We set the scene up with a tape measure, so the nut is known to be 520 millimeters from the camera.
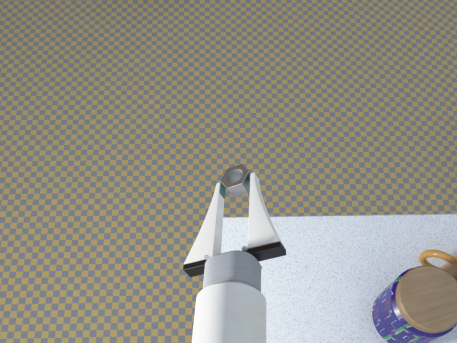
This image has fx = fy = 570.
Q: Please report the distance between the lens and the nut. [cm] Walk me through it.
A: Depth = 52.0 cm (given)
So the depth is 52.0 cm.
